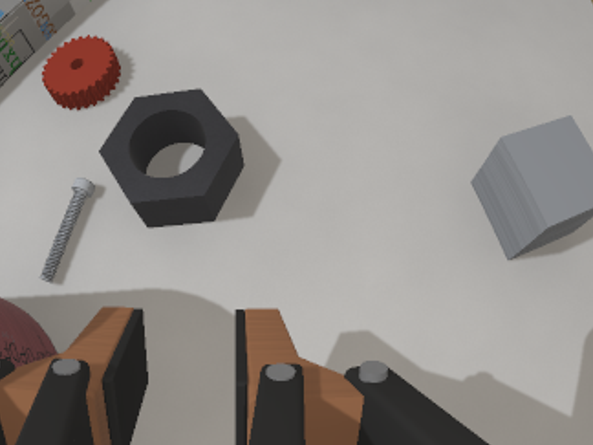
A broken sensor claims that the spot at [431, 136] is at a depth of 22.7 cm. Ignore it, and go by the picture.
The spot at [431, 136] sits 17.3 cm from the camera.
